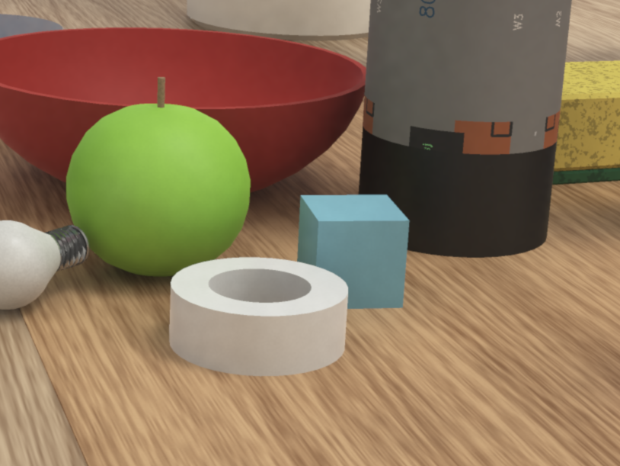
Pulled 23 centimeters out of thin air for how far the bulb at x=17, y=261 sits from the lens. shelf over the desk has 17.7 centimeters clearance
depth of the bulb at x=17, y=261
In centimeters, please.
48.7

